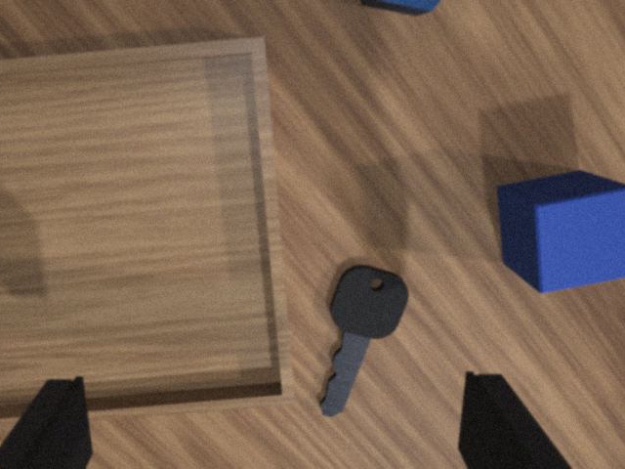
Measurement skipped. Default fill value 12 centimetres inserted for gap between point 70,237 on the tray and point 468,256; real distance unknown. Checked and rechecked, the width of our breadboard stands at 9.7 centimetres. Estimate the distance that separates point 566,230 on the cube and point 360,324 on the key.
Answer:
About 6.2 centimetres, straight-line.
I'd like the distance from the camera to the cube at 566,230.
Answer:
Close to 14 centimetres.
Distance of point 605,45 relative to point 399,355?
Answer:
10.4 centimetres
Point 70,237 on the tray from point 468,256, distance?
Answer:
Roughly 11.6 centimetres.
